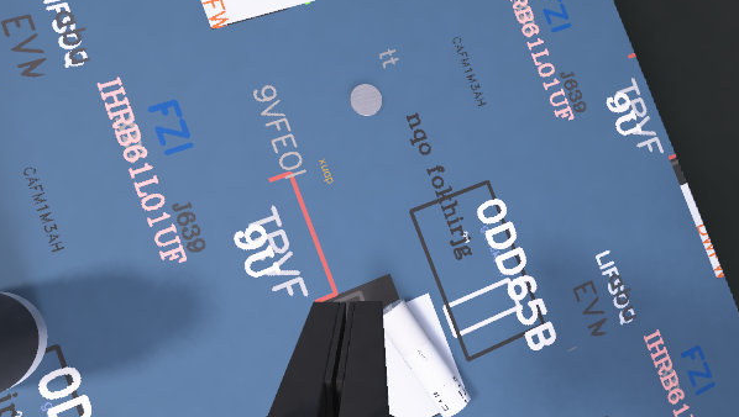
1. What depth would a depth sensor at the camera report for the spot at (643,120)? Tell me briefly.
Maybe 0.417 m.
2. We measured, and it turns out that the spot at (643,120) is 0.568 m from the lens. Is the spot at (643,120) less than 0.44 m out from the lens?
no
